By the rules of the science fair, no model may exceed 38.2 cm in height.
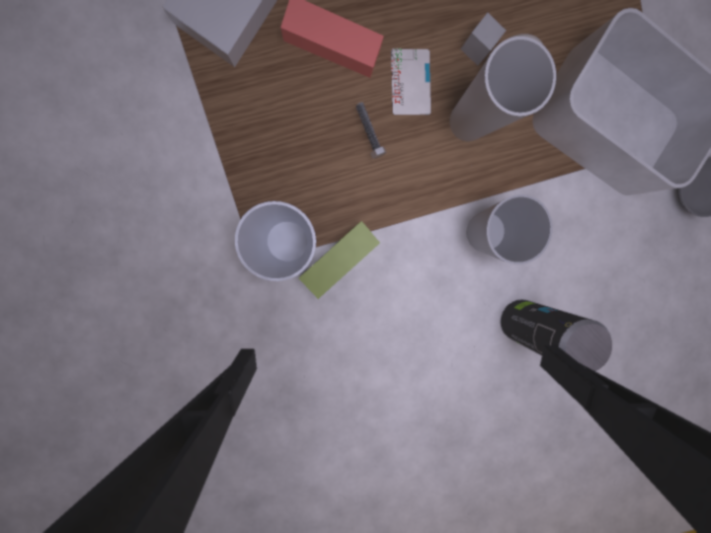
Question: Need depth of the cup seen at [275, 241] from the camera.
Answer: Around 39.6 cm

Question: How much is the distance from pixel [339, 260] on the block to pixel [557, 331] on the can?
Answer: Around 27.8 cm

